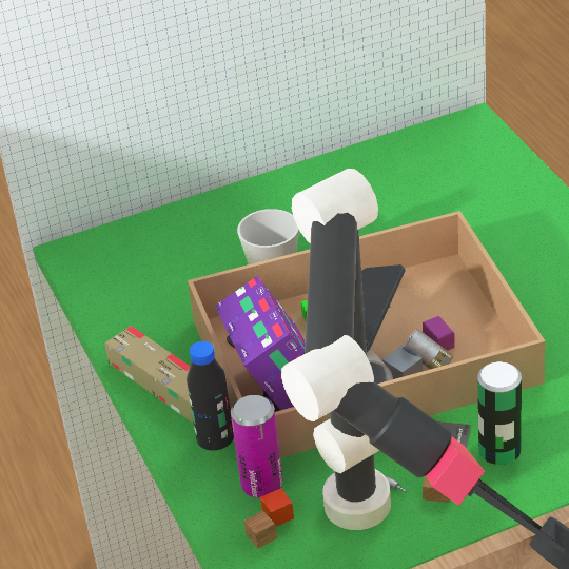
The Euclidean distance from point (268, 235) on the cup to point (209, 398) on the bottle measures 39 centimeters.
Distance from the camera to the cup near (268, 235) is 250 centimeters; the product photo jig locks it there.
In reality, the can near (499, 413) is 5 centimeters wide.
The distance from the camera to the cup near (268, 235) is 250 centimeters.
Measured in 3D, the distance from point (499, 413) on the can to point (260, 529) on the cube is 33 centimeters.
